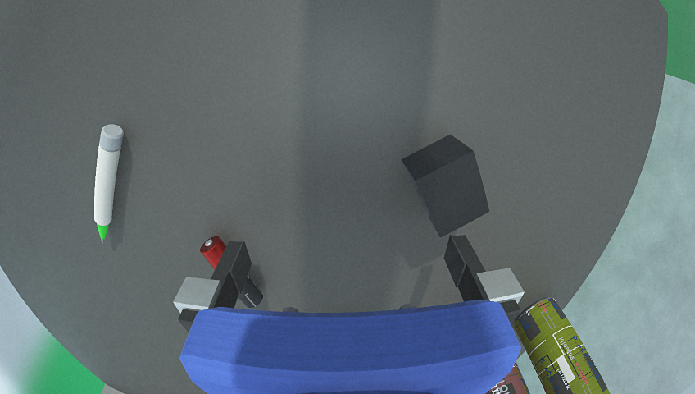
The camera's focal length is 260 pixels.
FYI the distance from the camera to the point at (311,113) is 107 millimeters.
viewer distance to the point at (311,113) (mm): 107
